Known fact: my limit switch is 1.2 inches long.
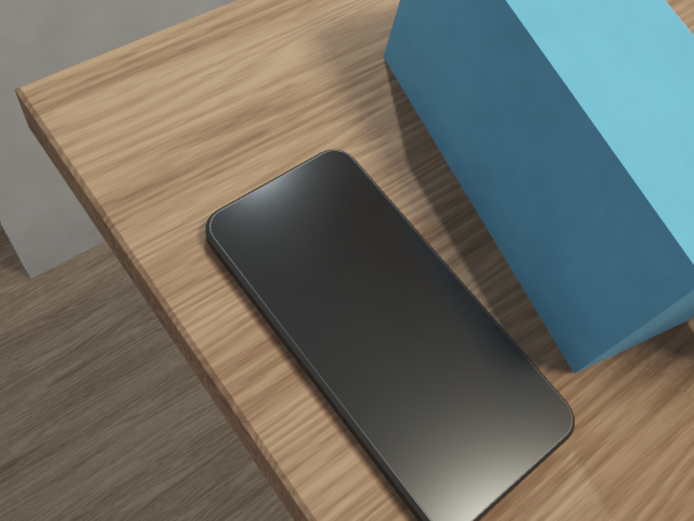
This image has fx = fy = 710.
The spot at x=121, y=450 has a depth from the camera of 38.5 inches.
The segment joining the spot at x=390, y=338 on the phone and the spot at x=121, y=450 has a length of 32.1 inches.
